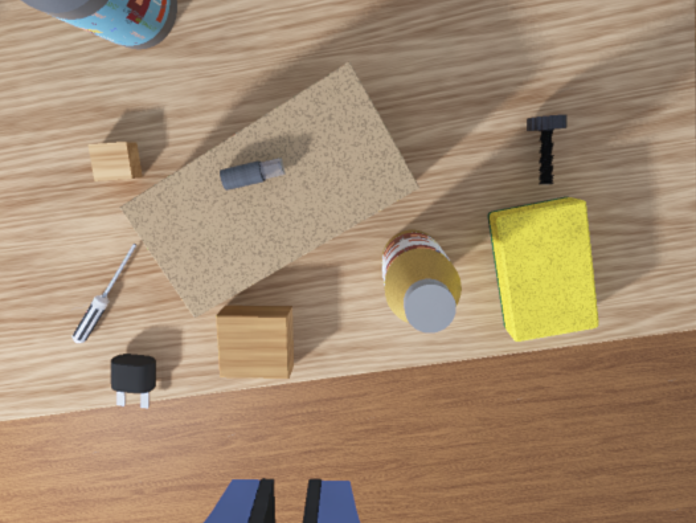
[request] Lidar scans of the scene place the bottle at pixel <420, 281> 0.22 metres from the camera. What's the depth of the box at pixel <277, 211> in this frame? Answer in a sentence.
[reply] The z-distance from the camera to the box at pixel <277, 211> is 0.267 metres.
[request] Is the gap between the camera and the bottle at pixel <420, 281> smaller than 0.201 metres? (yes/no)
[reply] No.
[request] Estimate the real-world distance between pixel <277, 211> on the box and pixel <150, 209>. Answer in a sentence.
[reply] The Euclidean distance from pixel <277, 211> on the box to pixel <150, 209> measures 0.071 metres.
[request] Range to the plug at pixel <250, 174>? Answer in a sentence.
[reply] The plug at pixel <250, 174> is at a depth of 0.252 metres.
